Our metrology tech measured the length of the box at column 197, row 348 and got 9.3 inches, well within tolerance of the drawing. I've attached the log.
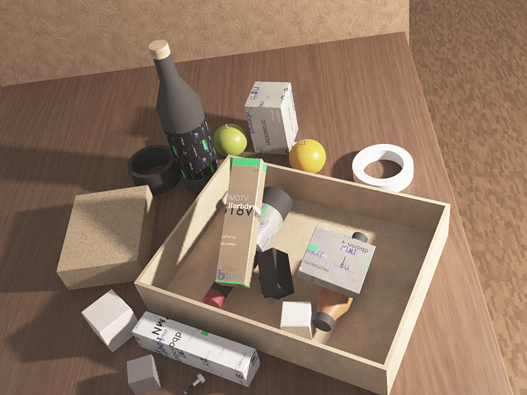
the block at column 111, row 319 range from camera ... 43.1 inches
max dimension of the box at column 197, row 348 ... 9.3 inches
